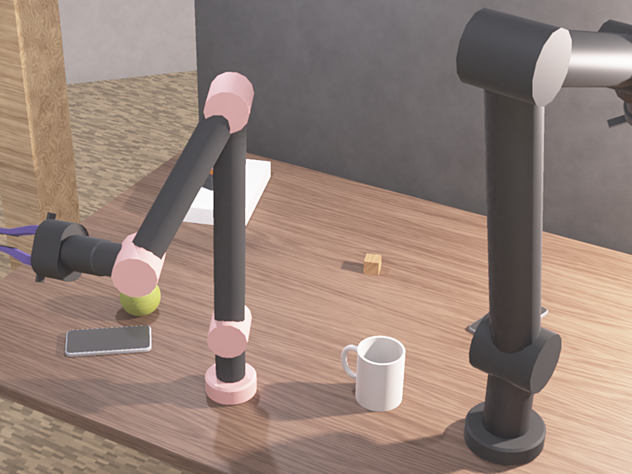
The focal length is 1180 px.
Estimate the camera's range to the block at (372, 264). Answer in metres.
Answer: 2.33 meters
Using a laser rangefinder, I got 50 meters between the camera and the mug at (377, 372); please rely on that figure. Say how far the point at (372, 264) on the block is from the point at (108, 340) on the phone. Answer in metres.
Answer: 0.55 meters
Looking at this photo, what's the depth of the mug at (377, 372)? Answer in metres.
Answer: Roughly 1.95 meters. The 50 meters figure must have the wrong number or unit.
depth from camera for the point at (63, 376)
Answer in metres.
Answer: 2.06 meters
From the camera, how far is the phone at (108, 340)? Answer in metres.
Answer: 2.13 meters
